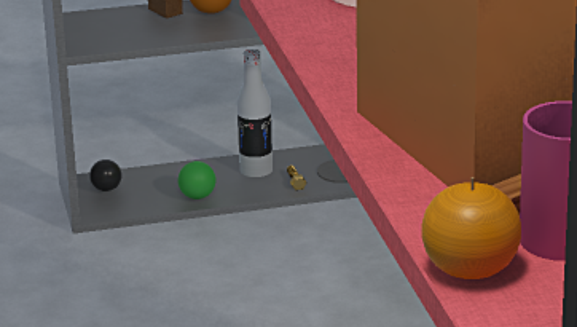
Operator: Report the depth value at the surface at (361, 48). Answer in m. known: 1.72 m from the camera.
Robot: That's 1.72 m.
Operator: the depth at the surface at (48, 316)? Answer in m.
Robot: 3.24 m.
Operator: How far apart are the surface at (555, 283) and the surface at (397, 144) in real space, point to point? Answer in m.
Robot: I get 0.26 m.
